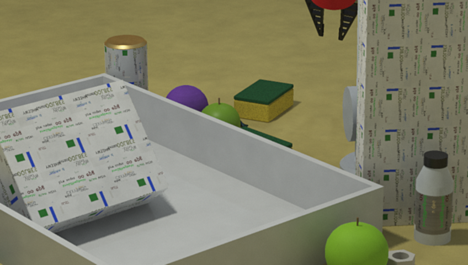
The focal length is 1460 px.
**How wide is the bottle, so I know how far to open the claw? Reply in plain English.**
For the bottle, the width is 0.04 metres.

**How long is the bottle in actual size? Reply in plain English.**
The span of the bottle along its longest direction is 0.12 metres.

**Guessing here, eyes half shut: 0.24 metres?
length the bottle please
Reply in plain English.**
Along its longest axis, the bottle measures 0.12 metres.

